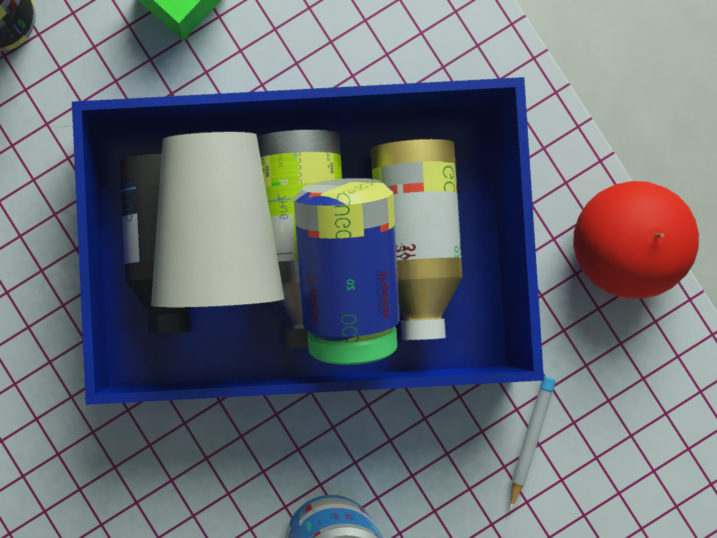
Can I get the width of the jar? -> I'd put it at 6.1 centimetres.
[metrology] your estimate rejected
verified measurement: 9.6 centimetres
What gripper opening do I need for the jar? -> 9.6 centimetres
